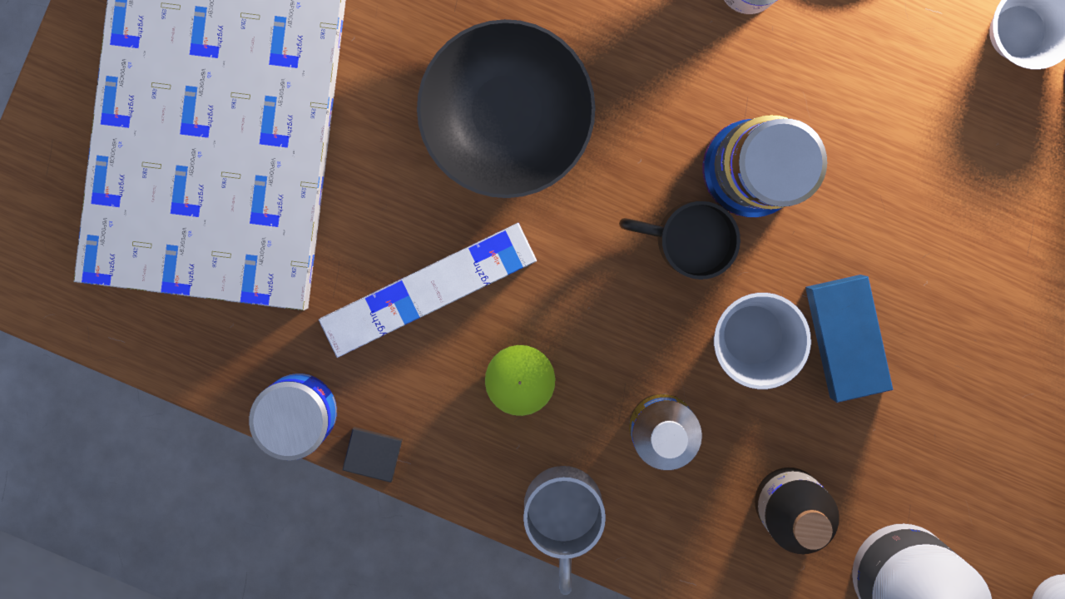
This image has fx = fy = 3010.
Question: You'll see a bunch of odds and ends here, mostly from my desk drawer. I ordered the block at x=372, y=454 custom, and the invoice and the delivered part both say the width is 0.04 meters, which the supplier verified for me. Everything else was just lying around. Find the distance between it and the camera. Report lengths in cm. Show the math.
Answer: Physical span = 4.0 cm (from the question)
Edges: (348, 448), (396, 460)
Span in pixels = √((396 − 348)² + (460 − 448)²) = 49 px
Distance = focal length × physical span ÷ span in pixels = 3010 × 4.0 ÷ 49 = 245.7 cm
